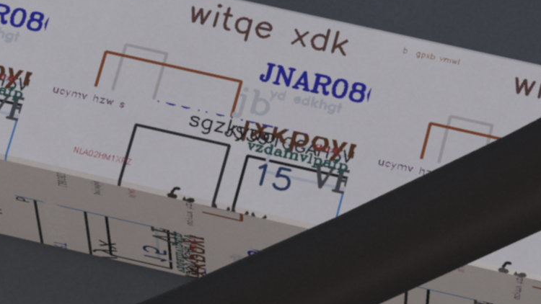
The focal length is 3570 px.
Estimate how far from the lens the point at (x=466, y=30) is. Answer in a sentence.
The distance from the camera to the point at (x=466, y=30) is 71.7 cm.

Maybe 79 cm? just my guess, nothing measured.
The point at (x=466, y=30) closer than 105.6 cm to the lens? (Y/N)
Y

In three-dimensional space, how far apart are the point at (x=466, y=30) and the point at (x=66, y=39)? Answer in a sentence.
A straight line from the point at (x=466, y=30) to the point at (x=66, y=39) would be 8.9 cm long.

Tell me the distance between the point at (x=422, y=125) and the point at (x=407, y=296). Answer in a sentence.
As the crow flies, the point at (x=422, y=125) to the point at (x=407, y=296) is 3.4 cm.

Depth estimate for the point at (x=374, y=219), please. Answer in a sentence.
The distance from the camera to the point at (x=374, y=219) is 39.9 cm.

